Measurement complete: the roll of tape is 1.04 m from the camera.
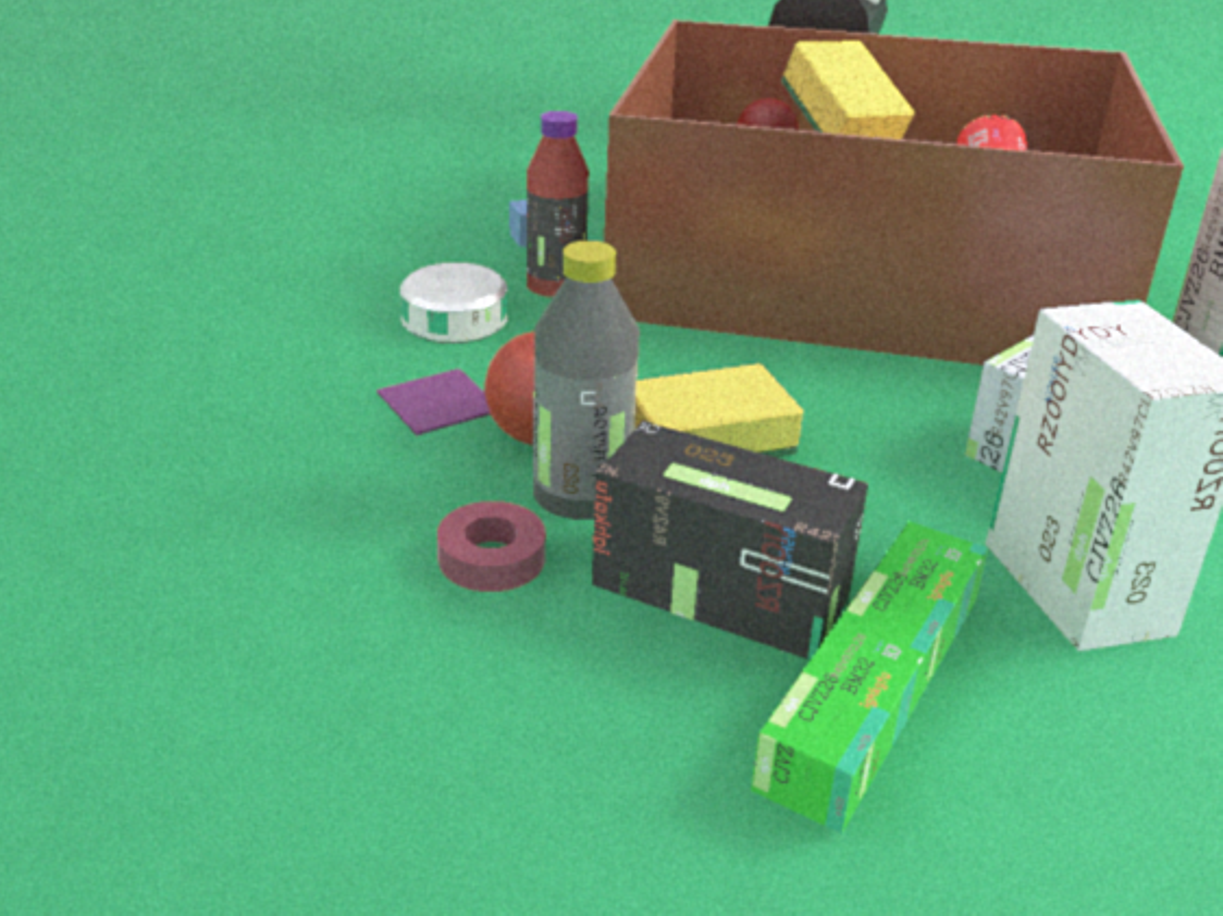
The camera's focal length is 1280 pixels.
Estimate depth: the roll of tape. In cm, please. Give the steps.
Depth ≈ 104.0 cm, as given
No estimate is needed, so the answer is 104.0 cm.
